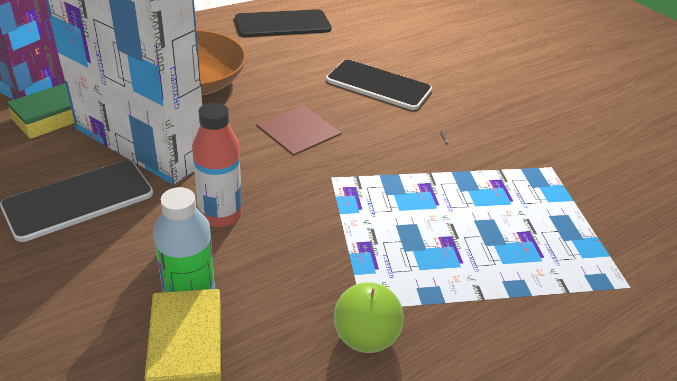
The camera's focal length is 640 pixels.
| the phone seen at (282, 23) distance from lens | 1.093 m. |
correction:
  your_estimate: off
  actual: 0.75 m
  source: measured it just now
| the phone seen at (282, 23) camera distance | 0.75 m. |
